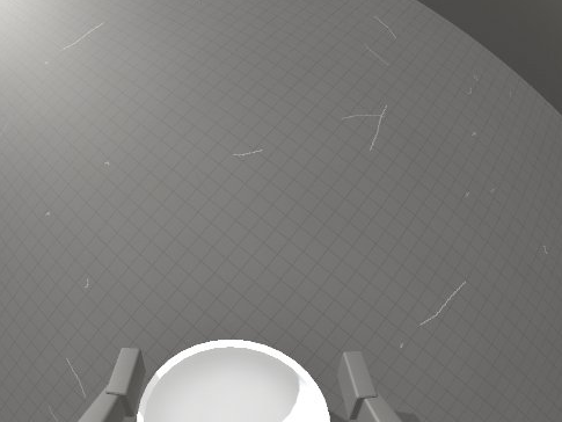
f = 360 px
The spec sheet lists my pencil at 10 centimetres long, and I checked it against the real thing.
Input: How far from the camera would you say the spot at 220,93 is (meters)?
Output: 0.205 m, roughly.
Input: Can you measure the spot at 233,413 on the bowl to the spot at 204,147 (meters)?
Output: Approximately 0.139 m.
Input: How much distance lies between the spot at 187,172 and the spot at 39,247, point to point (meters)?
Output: I'd say 0.096 m.
